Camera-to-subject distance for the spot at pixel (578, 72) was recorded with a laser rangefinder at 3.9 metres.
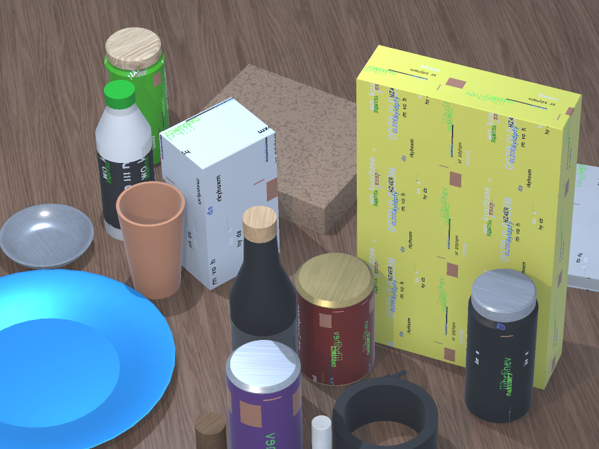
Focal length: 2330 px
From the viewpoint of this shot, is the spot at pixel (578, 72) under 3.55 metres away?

no

